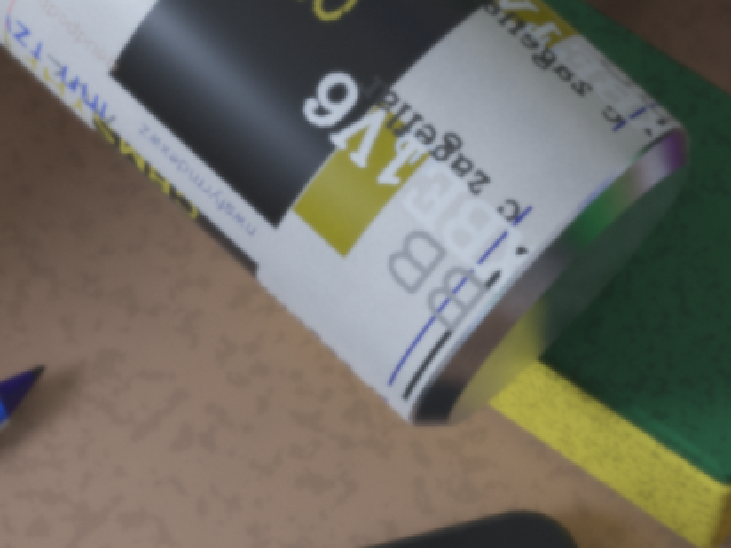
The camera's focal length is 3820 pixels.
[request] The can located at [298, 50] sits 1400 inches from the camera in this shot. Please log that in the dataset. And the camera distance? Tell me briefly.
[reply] I think there's been a mix-up: it looks like 23.9 inches, not 1400 inches.
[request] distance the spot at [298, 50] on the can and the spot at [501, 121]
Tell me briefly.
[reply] About 1.3 inches apart.
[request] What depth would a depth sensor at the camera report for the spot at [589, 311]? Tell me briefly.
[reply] It's 26.2 inches away.
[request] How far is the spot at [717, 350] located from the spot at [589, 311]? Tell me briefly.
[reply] I get 0.9 inches.
